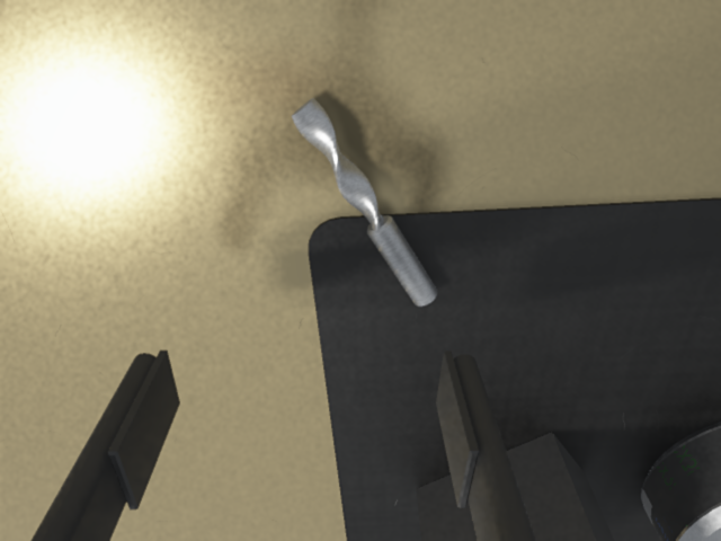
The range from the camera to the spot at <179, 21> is 121 mm.
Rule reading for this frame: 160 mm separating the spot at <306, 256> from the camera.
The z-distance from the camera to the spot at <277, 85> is 131 mm.
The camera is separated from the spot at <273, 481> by 228 mm.
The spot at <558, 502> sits 182 mm from the camera.
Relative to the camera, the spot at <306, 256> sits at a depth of 160 mm.
